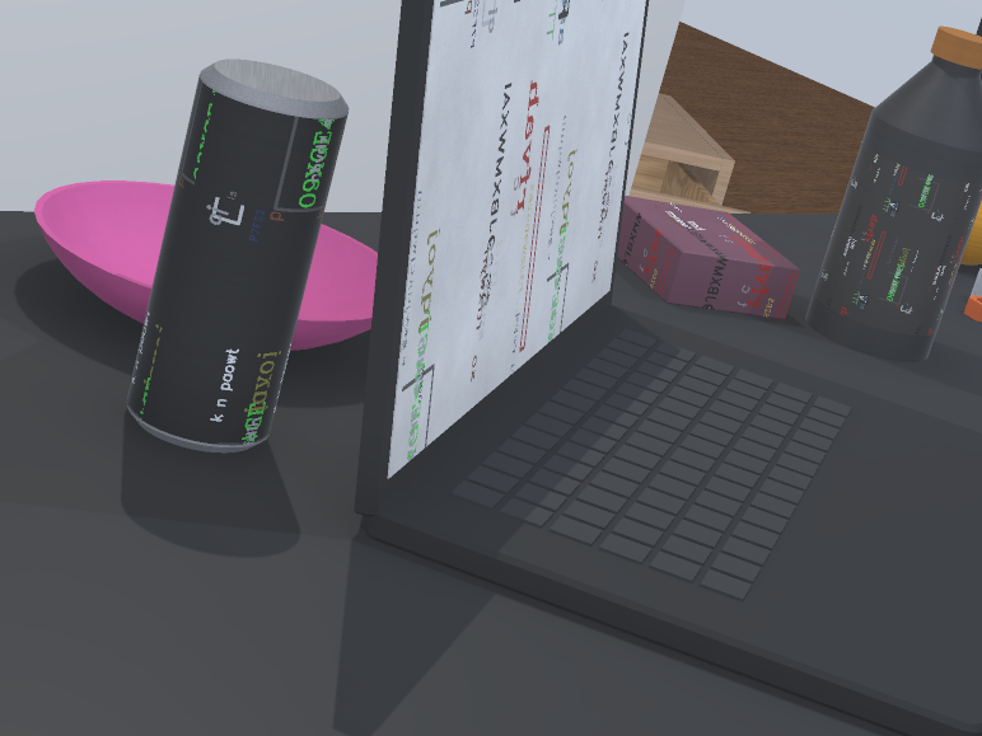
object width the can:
5.2 cm
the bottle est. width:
6.7 cm
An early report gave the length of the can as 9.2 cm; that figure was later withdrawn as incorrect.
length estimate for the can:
14 cm
